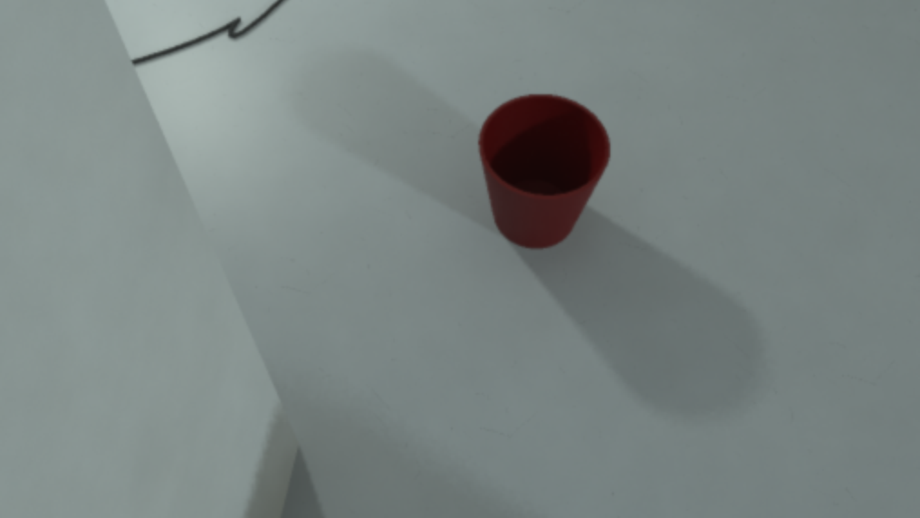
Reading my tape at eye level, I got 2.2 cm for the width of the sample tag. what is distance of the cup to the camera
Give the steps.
Real size ~ 9.0 cm
Opposite edges: (480, 136), (589, 197)
Size in the image = sqrt((589 - 480)**2 + (197 - 136)**2) = 125 px
Focal length ~ 890 px
Depth = focal length * real size / size in the image = 890 * 9.0 / 125 = 64.1 cm
